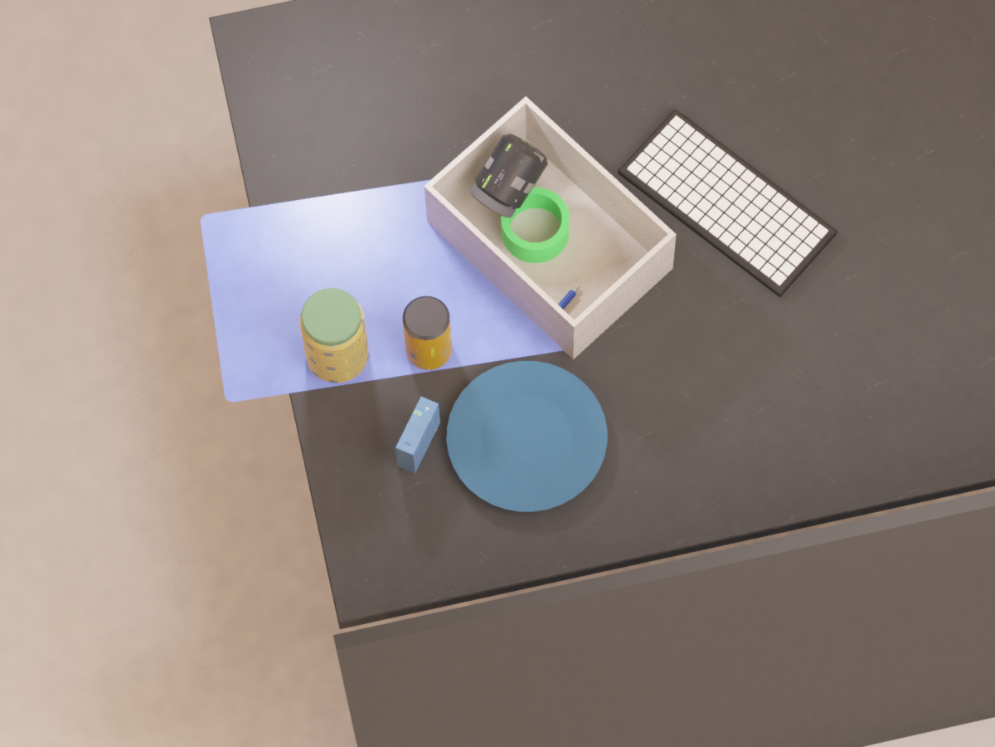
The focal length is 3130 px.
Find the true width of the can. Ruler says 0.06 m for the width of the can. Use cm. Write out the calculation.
Actual size = 6.0 cm (as stated)
Answer: 6.0 cm
